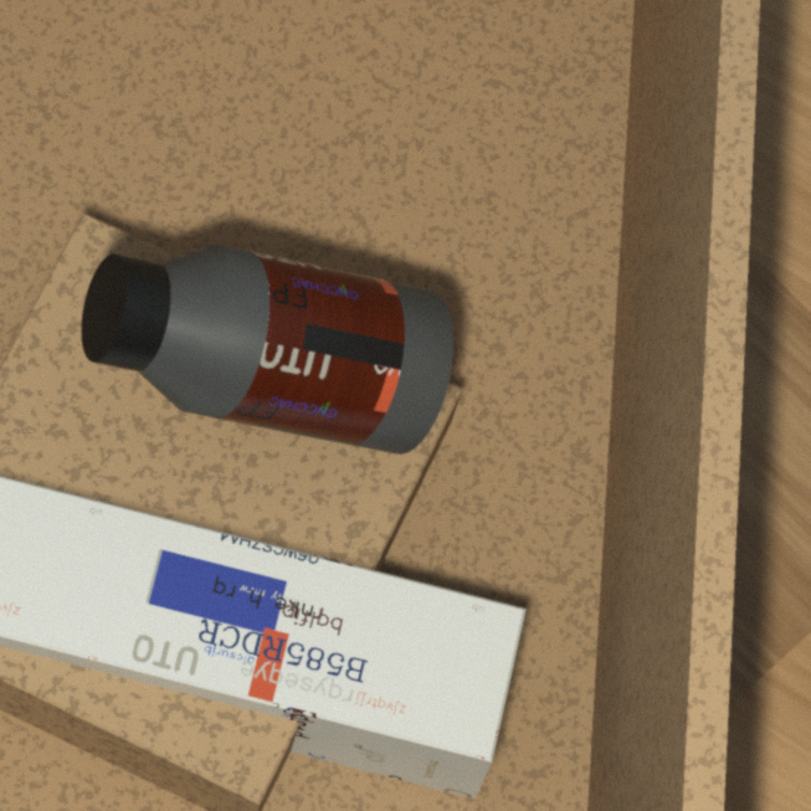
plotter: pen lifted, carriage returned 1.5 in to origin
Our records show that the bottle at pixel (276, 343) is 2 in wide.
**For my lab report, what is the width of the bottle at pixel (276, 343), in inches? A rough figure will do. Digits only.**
2

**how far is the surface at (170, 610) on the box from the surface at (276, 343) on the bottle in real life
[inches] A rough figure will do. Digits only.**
4

